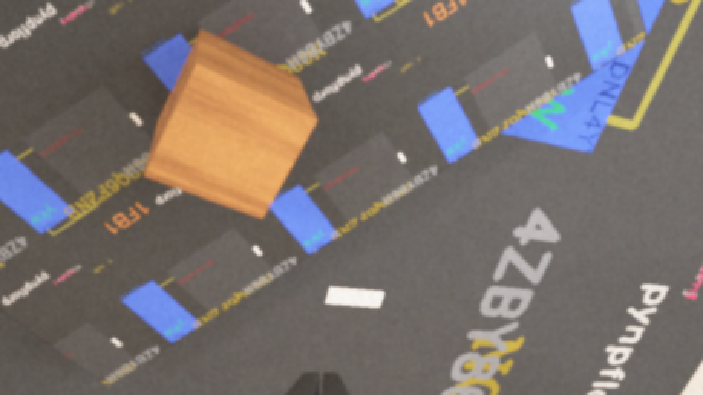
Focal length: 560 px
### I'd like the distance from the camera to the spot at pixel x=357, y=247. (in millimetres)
216 millimetres

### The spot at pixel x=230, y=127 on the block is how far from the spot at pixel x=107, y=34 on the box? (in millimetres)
47 millimetres

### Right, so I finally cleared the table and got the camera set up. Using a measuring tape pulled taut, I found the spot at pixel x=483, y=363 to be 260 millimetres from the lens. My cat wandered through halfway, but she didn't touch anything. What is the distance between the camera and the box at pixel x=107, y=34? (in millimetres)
142 millimetres

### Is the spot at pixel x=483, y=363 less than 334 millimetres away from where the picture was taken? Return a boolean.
True

